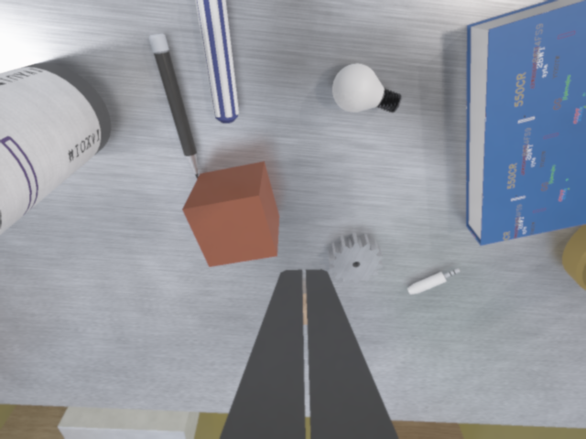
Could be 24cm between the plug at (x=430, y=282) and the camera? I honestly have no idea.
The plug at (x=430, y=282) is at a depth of 29.6cm.
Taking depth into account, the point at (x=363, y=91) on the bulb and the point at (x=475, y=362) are 34.6cm apart.
